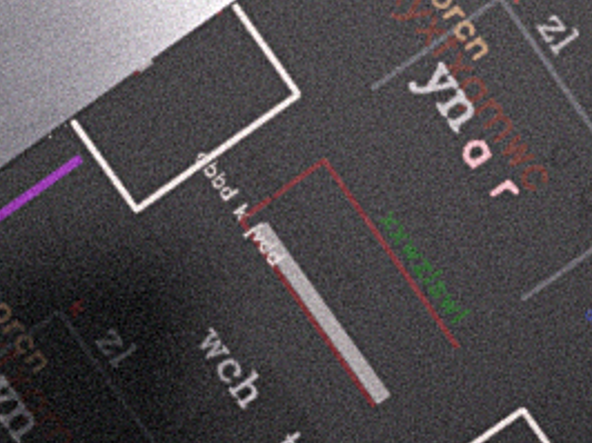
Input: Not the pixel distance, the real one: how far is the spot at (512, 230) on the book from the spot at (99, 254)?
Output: Around 8.2 centimetres.
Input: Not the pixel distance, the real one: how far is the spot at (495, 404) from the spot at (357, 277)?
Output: 3.8 centimetres
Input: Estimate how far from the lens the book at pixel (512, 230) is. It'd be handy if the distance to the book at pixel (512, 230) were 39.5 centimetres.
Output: It's about 21.5 centimetres away.
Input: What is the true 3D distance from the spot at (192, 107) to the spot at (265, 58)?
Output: Looks like 1.7 centimetres.
